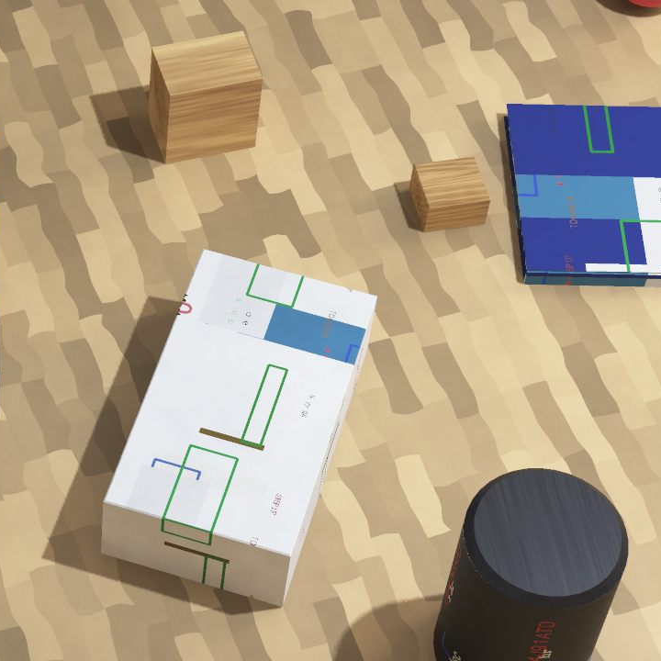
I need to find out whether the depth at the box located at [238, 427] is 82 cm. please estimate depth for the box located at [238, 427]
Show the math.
Actual size ≈ 17.1 cm
Edges: (185, 577), (286, 271)
Size in pixels = √((286 − 185)² + (577 − 271)²) = 322 px
Focal length ≈ 2390 px
Distance from the camera = focal length × actual size ÷ size in pixels = 2390 × 17.1 ÷ 322 = 126.9 cm
